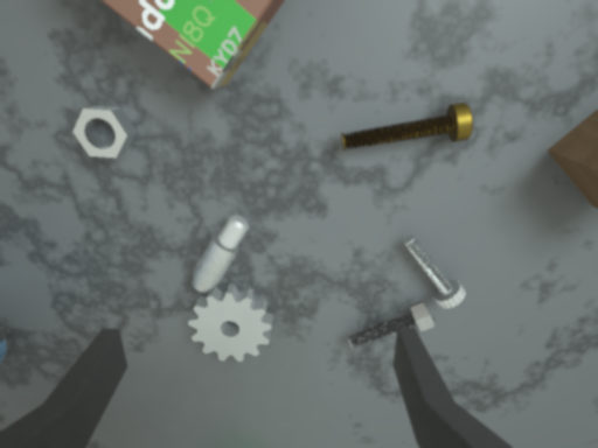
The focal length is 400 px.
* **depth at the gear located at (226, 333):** 8.1 inches
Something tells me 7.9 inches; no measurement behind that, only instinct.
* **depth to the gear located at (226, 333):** 8.1 inches
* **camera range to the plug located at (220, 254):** 7.1 inches
